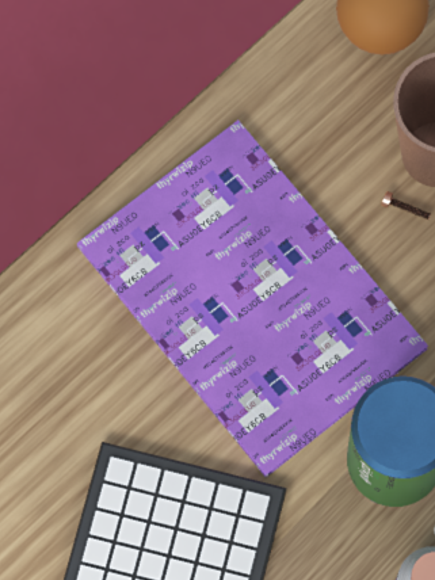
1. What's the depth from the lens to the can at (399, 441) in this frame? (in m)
~1.42 m.
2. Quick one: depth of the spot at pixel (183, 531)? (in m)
~1.52 m.
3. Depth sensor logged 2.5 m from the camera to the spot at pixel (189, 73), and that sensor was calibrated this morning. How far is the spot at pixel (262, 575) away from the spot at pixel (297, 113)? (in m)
~0.33 m.
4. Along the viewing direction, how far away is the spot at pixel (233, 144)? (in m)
~1.58 m.
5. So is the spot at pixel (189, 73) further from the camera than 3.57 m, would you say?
No.
